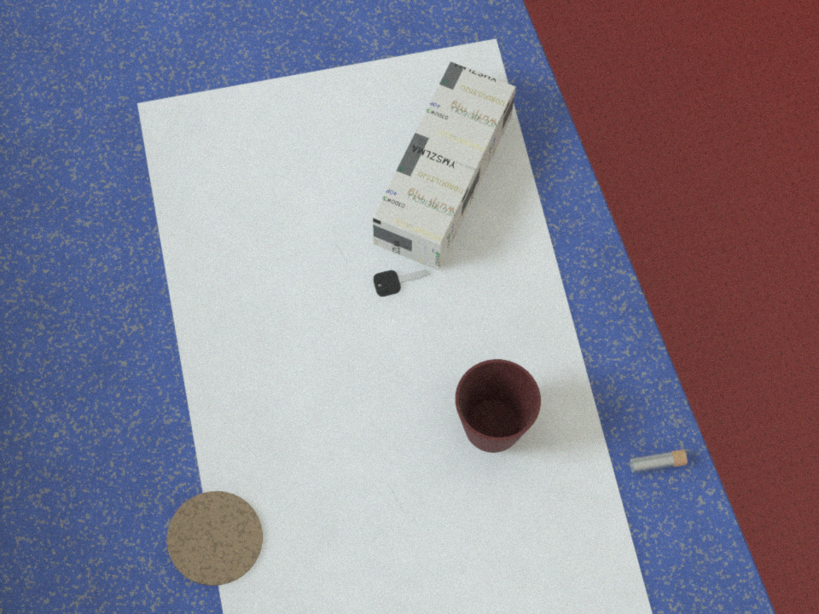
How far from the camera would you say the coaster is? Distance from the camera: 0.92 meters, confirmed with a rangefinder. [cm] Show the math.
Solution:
Distance from the camera ≈ 92.0 cm (from the question)
So the depth is 92.0 cm.
